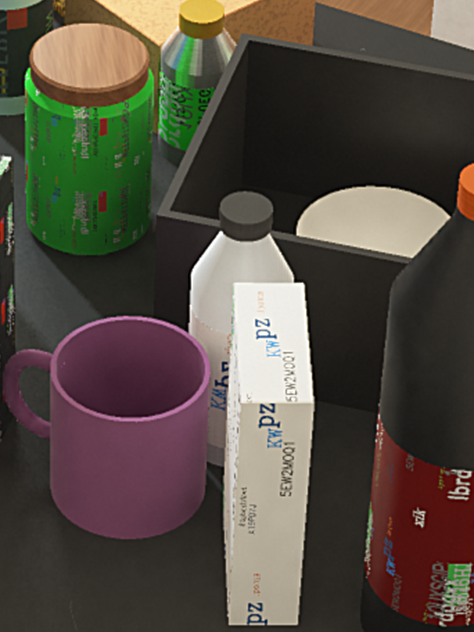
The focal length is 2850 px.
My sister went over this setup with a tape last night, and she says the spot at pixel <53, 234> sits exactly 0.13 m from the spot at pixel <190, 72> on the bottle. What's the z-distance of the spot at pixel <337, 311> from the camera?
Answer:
About 1.53 m
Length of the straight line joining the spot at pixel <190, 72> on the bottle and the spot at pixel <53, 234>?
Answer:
0.13 m
